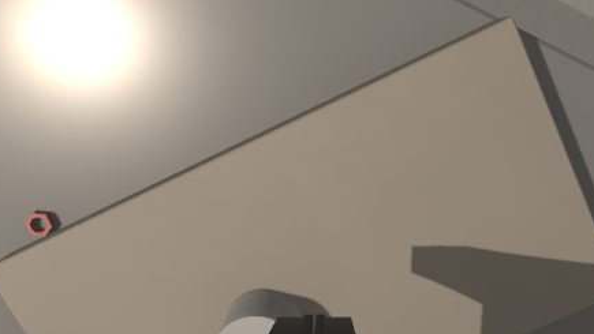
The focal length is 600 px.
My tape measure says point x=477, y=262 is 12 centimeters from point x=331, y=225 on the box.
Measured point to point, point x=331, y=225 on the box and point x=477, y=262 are 12 centimeters apart.
